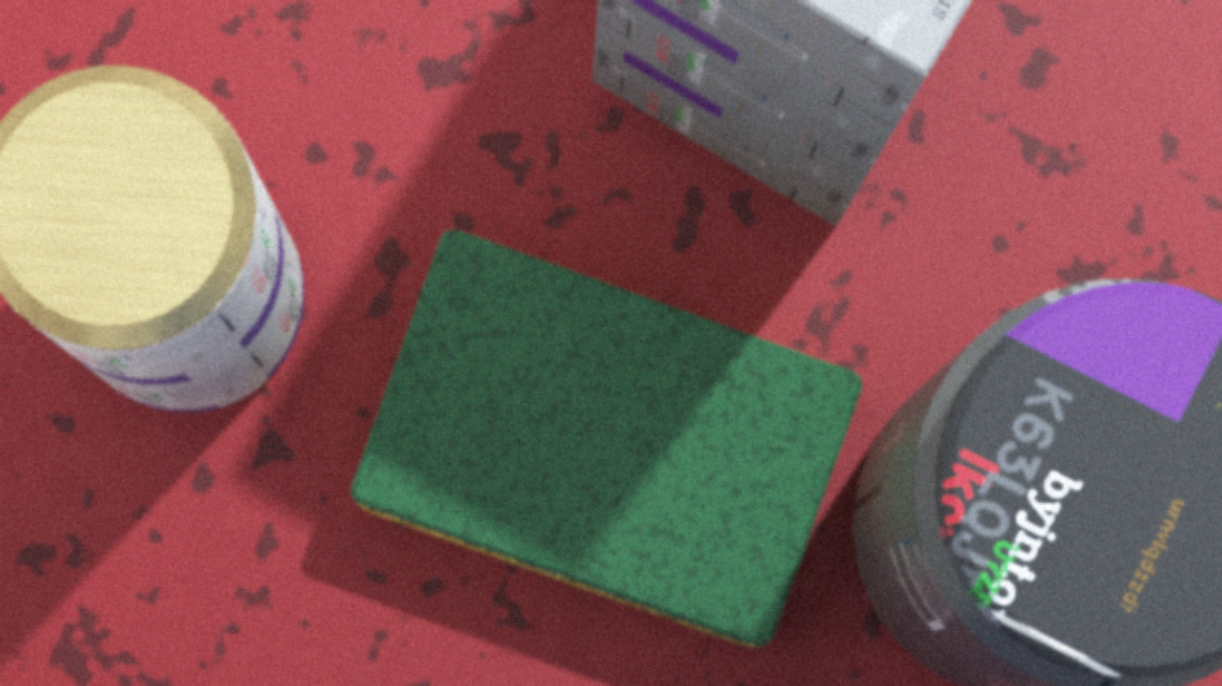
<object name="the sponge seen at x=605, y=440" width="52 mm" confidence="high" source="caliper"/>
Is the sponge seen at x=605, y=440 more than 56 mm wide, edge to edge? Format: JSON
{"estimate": false}
